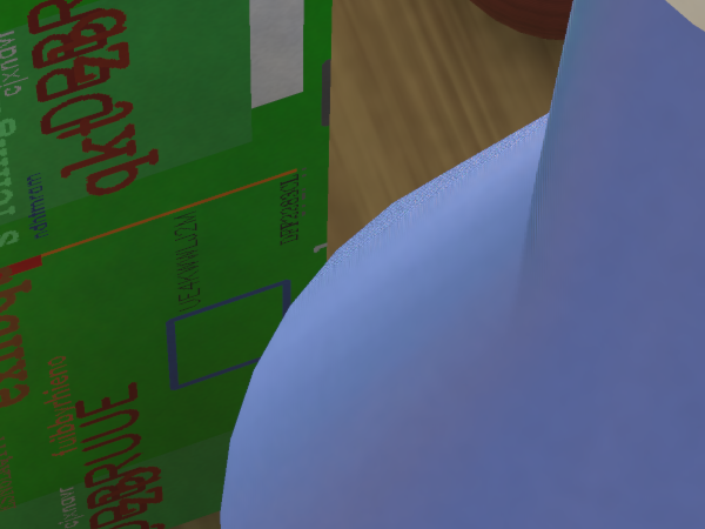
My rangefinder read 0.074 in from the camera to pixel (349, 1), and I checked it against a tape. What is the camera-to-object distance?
I think there's been a mix-up: it looks like 20.9 in, not 0.074 in.

